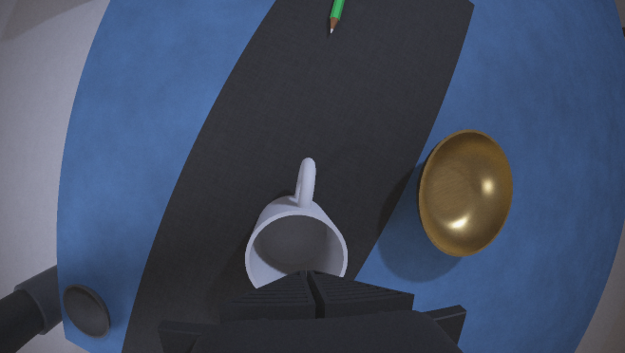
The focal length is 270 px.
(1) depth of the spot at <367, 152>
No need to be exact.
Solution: About 11 inches
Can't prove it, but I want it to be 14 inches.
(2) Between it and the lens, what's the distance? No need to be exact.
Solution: About 11 inches
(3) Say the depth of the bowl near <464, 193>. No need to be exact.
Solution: About 11 inches
